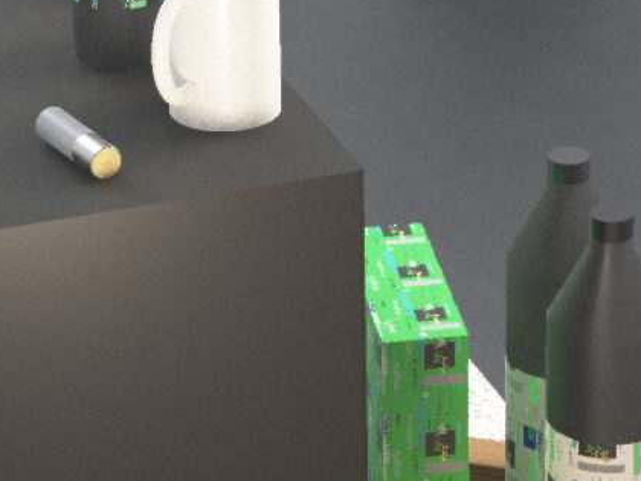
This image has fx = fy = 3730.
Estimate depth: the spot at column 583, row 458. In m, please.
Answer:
The camera is 2.6 m from the spot at column 583, row 458.
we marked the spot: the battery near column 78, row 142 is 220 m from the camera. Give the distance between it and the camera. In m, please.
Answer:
Roughly 2.2 m. The 220 m figure must have the wrong number or unit.
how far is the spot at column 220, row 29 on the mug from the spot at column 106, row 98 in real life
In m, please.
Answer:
Around 0.1 m.
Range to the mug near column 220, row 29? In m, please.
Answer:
Depth: 2.2 m.
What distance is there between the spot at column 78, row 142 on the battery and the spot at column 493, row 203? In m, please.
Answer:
Approximately 2.9 m.
